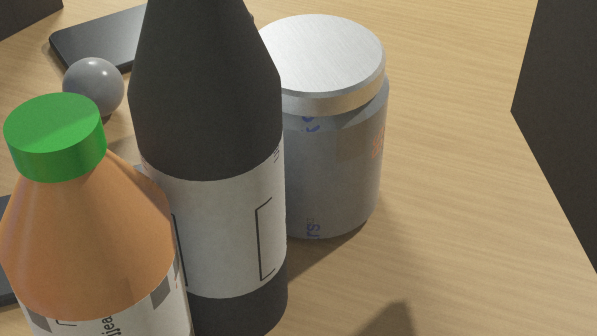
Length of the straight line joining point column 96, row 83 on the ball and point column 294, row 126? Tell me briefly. Estimated: 172mm.
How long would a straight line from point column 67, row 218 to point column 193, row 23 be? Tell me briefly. ~77mm
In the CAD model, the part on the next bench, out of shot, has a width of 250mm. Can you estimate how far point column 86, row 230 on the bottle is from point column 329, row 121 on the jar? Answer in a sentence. My estimate is 142mm.
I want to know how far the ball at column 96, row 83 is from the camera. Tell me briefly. 456mm or so.
